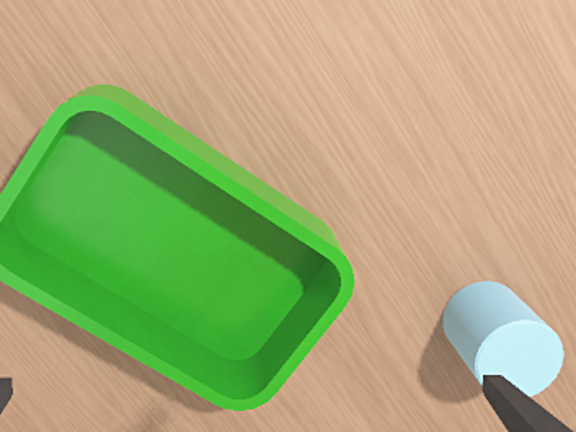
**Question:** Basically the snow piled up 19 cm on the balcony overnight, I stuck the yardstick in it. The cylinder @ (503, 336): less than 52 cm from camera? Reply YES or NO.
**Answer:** YES.

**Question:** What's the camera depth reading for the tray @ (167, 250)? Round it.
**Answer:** 35 cm.

